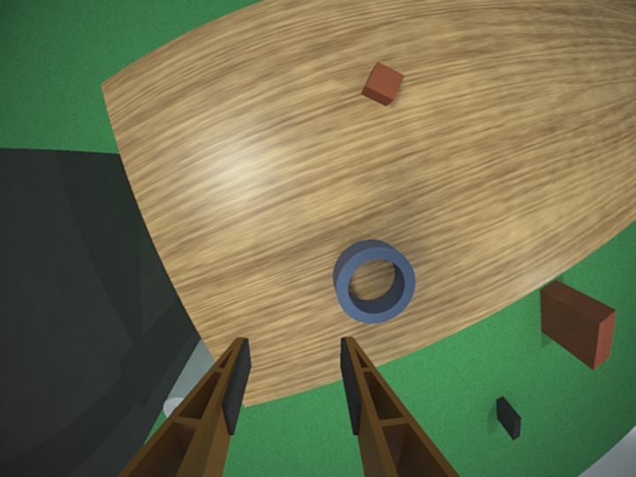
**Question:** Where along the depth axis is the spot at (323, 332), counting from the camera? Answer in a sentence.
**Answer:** The distance from the camera to the spot at (323, 332) is 17.6 inches.

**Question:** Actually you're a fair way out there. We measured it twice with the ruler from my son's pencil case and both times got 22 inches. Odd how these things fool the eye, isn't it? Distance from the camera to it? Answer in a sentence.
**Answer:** Measured from the camera, the spot at (323, 332) is 22 inches away.

